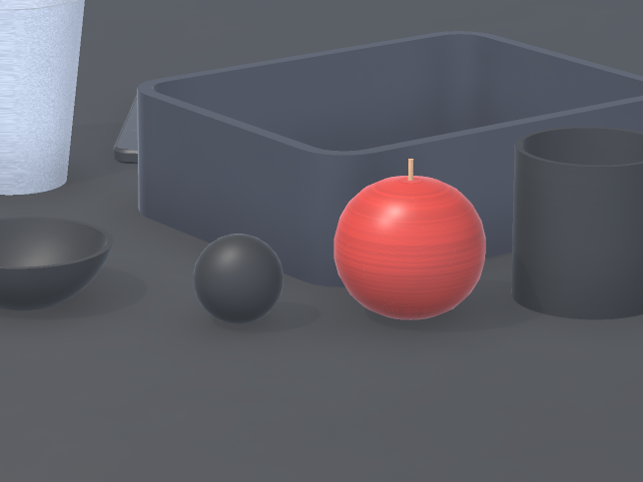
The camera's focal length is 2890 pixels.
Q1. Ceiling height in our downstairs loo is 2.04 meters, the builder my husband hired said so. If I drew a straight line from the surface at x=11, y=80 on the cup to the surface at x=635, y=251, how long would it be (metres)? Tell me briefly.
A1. About 0.38 meters, straight-line.

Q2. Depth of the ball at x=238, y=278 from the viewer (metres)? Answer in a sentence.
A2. That's 1.35 meters.

